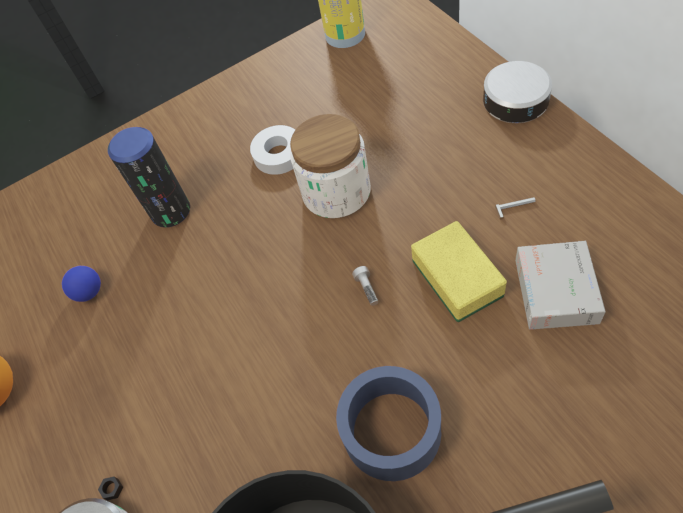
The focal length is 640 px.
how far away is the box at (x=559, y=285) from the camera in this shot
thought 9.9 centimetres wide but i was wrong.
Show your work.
Actual size ≈ 7.6 cm
Edge pixels: (521, 288), (596, 282)
Apparent size = √((596 − 521)² + (288 − 282)²) = 75 px
Depth = focal length × actual size ÷ apparent size = 640 × 7.6 ÷ 75 = 64.9 cm
